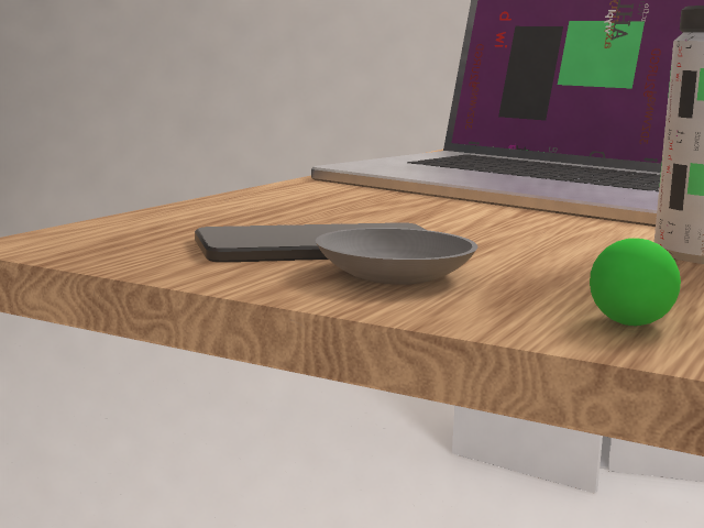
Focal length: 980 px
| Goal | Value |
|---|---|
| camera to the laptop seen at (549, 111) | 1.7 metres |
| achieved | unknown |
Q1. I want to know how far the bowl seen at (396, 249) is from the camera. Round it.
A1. 0.56 metres.

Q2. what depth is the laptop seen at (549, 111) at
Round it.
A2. 1.01 metres.

